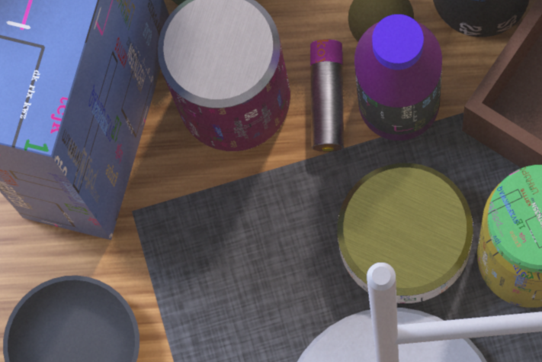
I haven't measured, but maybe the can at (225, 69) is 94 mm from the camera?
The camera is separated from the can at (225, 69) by 1157 mm.
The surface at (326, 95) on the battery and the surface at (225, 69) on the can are 106 mm apart.
